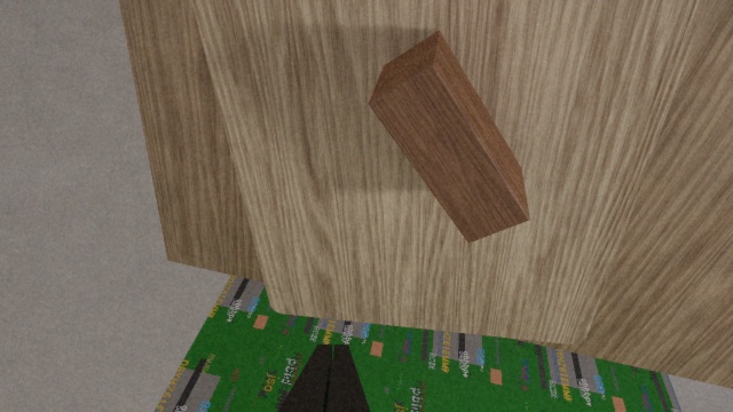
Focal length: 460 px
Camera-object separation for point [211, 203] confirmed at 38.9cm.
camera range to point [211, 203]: 38.9cm
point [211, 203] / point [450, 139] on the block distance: 22.7cm
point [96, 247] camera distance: 149.5cm
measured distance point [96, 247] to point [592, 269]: 154.4cm
